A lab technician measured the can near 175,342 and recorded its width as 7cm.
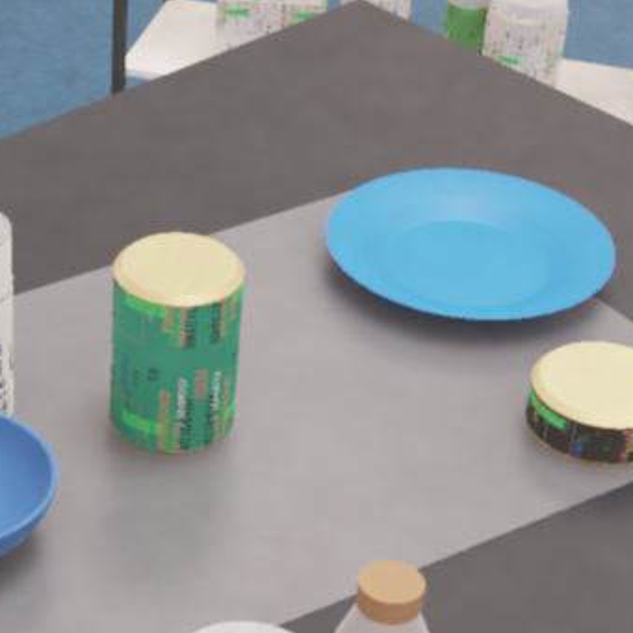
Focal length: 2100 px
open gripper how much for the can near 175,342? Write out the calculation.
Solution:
Actual size ≈ 7.0 cm (given)
So the width is 7.0 cm.
